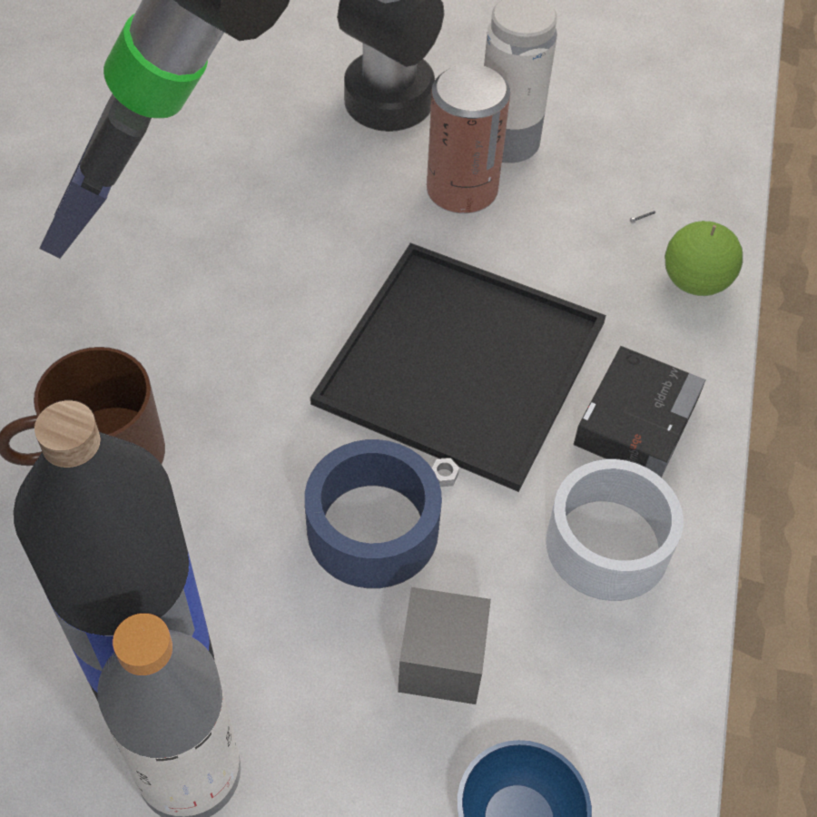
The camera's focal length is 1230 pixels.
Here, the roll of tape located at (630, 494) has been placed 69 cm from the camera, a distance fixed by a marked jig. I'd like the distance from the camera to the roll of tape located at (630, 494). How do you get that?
Distance from the camera ≈ 69.0 cm (your figure)
Answer: 69.0 cm
